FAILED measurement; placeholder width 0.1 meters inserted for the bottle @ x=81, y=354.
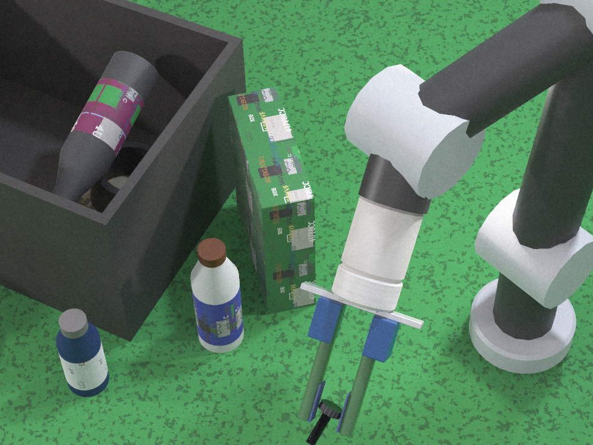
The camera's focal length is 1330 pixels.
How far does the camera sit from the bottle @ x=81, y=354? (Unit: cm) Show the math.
Real span ≈ 4.7 cm
Edge pixels: (59, 358), (102, 346)
Apparent span = √((102 - 59)² + (358 - 346)²) = 45 px
Depth = focal length · real span / apparent span = 1330 · 4.7 / 45 = 138.9 cm
